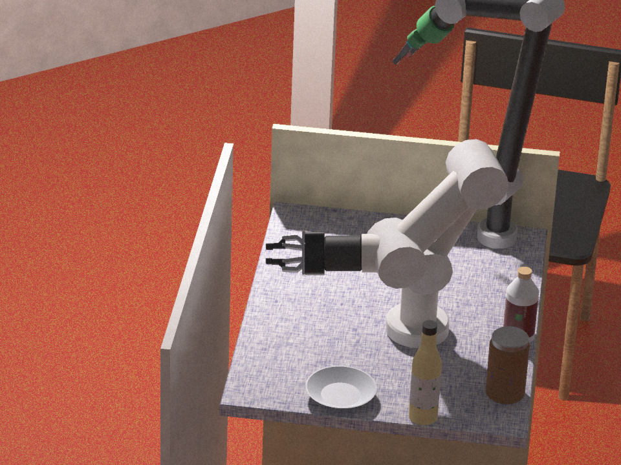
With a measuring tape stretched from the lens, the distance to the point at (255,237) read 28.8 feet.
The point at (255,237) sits 28.8 feet from the camera.
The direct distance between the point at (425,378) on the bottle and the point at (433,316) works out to 1.2 feet.
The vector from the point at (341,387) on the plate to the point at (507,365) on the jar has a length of 1.4 feet.
